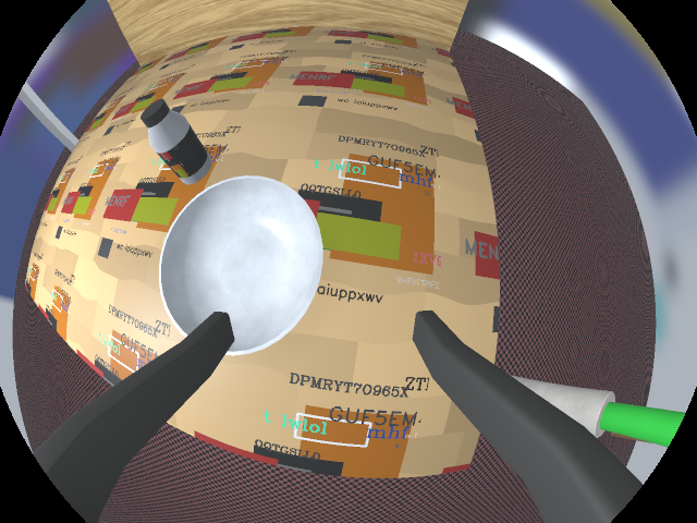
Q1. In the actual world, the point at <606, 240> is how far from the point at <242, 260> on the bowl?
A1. Approximately 101.1 in.

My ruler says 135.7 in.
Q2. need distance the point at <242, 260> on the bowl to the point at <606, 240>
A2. 135.7 in.

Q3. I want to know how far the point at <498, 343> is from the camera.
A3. Approximately 45.7 in.

